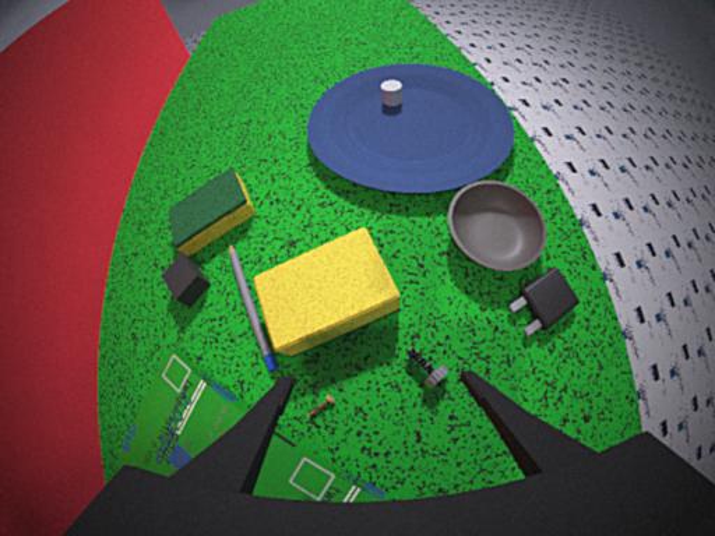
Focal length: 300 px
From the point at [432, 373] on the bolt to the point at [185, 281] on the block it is 224 millimeters.
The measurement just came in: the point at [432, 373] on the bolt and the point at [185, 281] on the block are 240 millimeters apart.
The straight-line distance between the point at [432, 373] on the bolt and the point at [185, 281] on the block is 240 millimeters.
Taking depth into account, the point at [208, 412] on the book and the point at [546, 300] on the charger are 302 millimeters apart.
